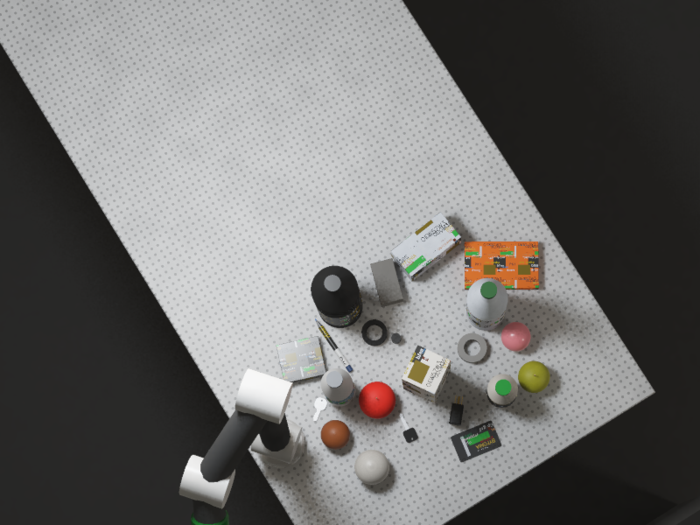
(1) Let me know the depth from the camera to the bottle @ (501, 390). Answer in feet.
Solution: Somewhere near 13.5 feet.
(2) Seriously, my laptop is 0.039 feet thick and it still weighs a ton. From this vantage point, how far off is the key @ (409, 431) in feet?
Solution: 13.9 feet, roughly.
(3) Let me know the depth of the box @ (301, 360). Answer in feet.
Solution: Roughly 13.9 feet from the viewpoint.
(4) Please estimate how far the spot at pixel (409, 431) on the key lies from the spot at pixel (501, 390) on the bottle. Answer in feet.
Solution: The distance is about 0.7 feet.
